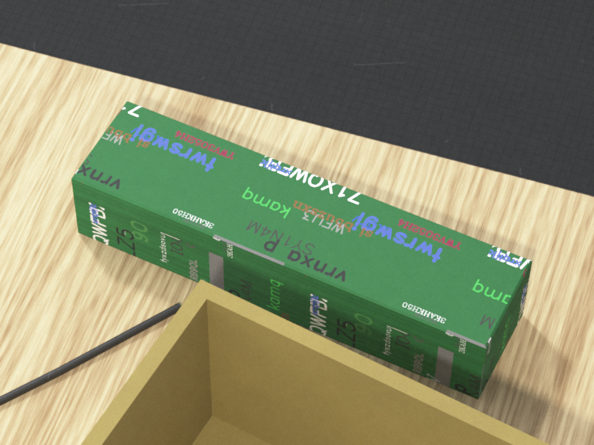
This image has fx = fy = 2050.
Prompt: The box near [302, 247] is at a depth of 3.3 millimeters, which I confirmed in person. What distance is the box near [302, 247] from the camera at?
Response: Roughly 789 millimeters. The 3.3 millimeters figure must have the wrong number or unit.

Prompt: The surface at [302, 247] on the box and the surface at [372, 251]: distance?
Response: About 27 millimeters.

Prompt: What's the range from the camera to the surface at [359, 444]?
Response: Somewhere near 741 millimeters.

